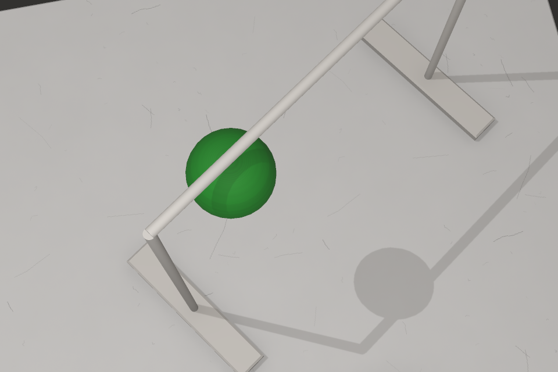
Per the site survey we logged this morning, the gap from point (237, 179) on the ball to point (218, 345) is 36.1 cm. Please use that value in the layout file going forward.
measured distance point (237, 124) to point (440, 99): 22.9 cm
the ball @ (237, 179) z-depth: 64.4 cm
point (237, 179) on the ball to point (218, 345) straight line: 36.1 cm
